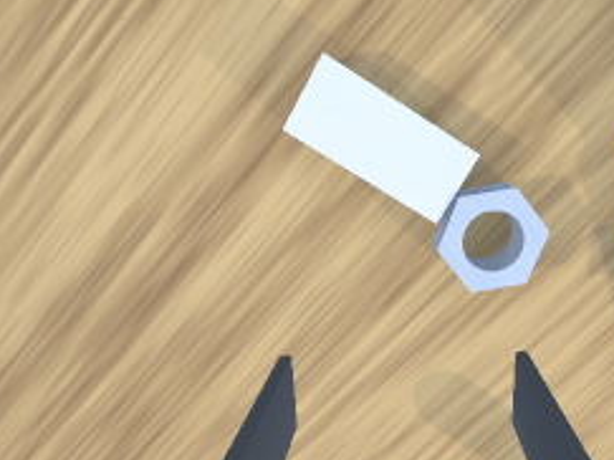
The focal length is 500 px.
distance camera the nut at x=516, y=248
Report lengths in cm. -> roughly 19 cm
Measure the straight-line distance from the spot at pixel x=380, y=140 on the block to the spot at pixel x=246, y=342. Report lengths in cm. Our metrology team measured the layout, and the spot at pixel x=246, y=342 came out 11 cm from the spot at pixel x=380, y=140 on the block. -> 11 cm
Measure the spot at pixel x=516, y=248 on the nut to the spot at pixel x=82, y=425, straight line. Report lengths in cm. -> roughly 22 cm
